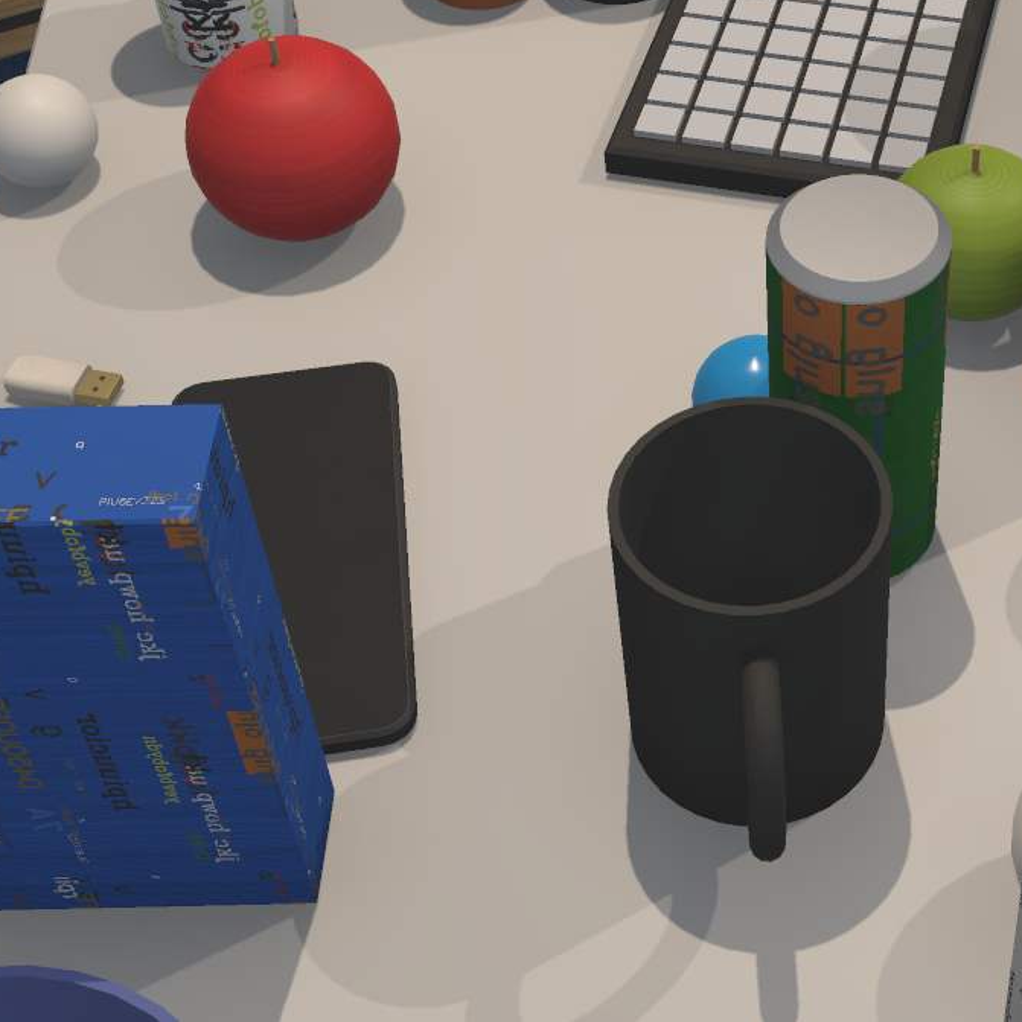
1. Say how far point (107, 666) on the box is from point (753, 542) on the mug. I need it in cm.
Close to 19.8cm.
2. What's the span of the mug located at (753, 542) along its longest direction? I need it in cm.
Around 12.1cm, longest side.
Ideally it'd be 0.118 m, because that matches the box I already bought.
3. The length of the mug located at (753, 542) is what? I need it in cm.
It measures roughly 12.1cm.
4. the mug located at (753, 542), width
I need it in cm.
The mug located at (753, 542): about 7.3cm.
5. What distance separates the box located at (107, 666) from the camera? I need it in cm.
About 52.1cm.
